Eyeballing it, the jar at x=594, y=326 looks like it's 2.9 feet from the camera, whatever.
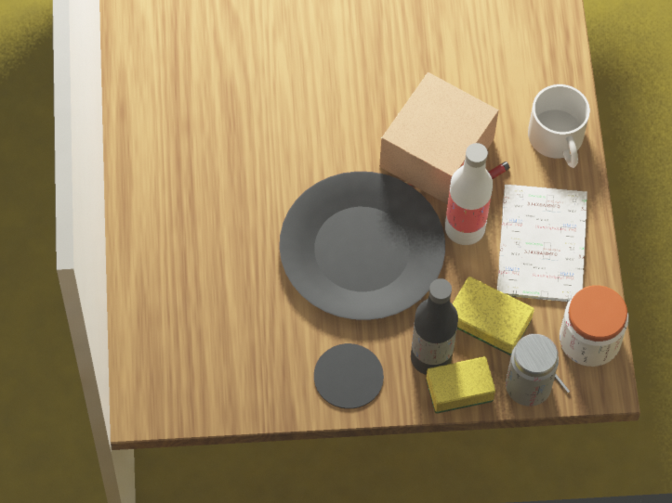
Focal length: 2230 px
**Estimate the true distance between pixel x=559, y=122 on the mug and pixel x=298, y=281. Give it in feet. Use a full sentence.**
The distance from pixel x=559, y=122 on the mug to pixel x=298, y=281 is 1.6 feet.

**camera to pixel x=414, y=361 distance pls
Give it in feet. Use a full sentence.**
Seen from the camera, pixel x=414, y=361 lies at a depth of 10.5 feet.

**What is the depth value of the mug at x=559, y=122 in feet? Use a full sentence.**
Seen from the camera, the mug at x=559, y=122 lies at a depth of 11.1 feet.

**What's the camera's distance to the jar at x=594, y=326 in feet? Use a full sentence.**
The range from the camera to the jar at x=594, y=326 is 10.3 feet.

